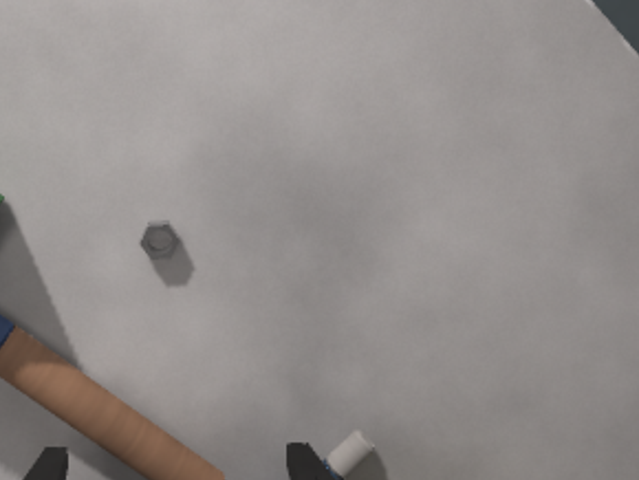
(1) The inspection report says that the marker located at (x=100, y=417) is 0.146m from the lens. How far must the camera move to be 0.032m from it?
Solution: Going by the figure you gave, it's 0.114m.
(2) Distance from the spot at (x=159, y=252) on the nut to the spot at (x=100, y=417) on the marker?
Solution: Straight line: 0.036m.
